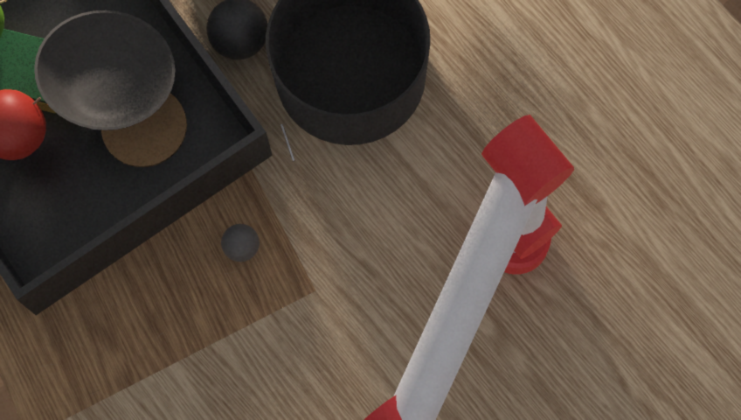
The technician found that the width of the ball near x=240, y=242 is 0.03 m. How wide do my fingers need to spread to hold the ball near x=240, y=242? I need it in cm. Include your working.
Physical size = 3.0 cm (given)
No estimate is needed, so the answer is 3.0 cm.
